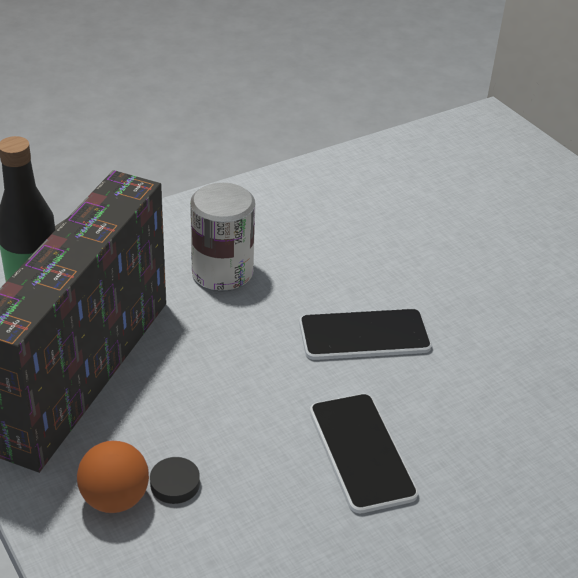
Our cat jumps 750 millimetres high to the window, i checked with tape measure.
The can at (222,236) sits 1183 millimetres from the camera.
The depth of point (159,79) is 3095 millimetres.
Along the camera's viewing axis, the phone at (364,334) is 1183 millimetres out.
